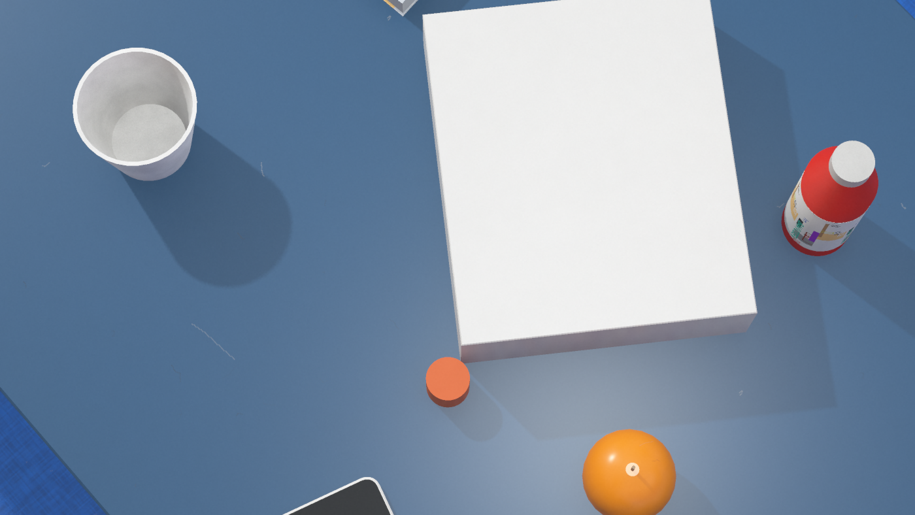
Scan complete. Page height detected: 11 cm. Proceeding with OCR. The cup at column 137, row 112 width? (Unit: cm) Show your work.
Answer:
Distance ≈ 164.2 cm
Opposite edges: (85, 73), (190, 144)
Apparent span = √((190 - 85)² + (144 - 73)²) = 127 px
Focal length ≈ 2240 px
Physical span = distance · apparent span / focal length = 164.2 · 127 / 2240 = 9.3 cm
